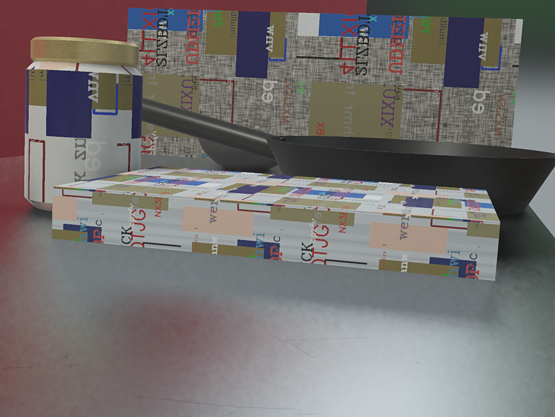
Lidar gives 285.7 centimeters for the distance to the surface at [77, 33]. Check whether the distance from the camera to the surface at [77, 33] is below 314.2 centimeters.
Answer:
yes
